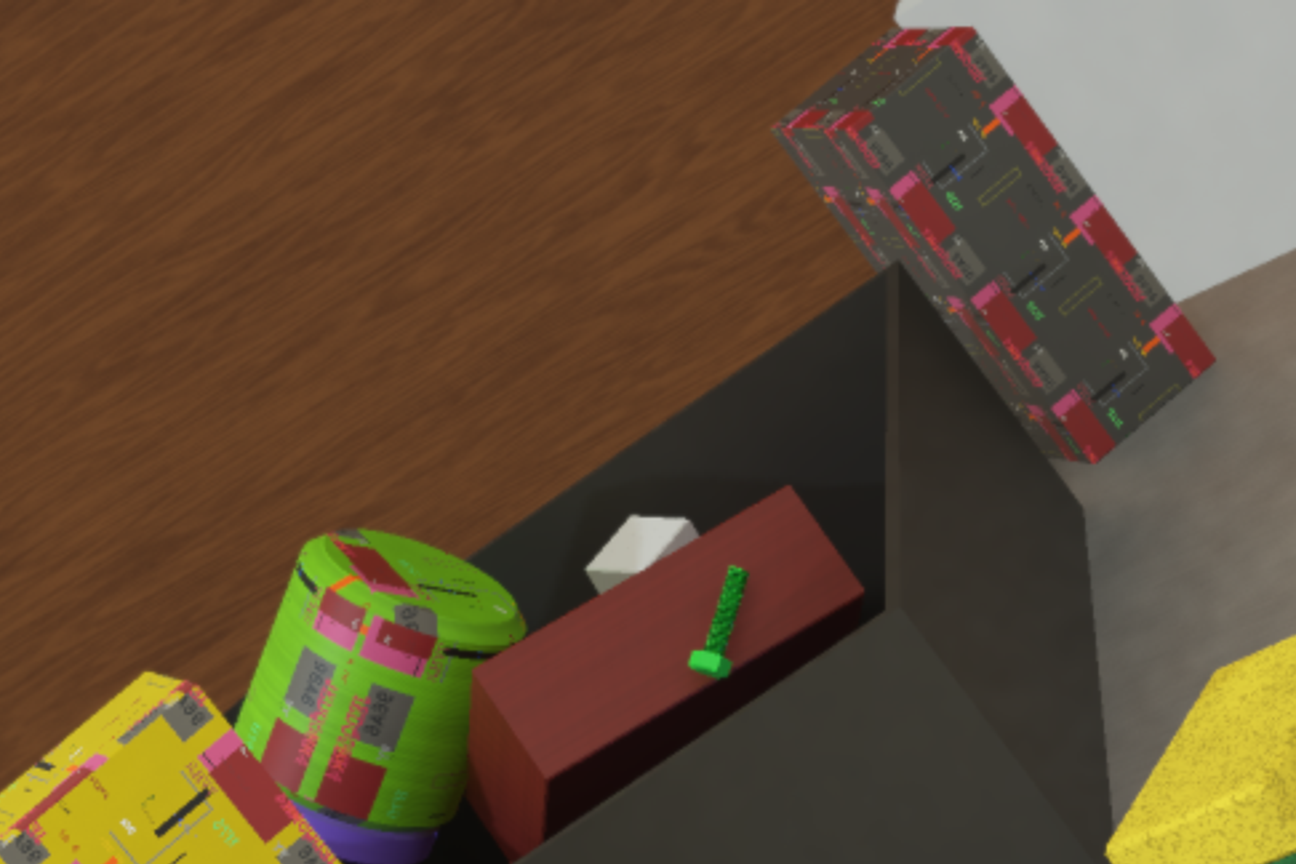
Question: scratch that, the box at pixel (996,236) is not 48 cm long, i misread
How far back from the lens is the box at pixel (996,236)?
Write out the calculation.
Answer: True size ≈ 18.1 cm
Edge pixels: (856, 58), (1133, 430)
Size in the image = √((1133 − 856)² + (430 − 58)²) = 464 px
Focal length ≈ 6390 px
Distance from the camera = focal length × true size ÷ size in the image = 6390 × 18.1 ÷ 464 = 249.3 cm
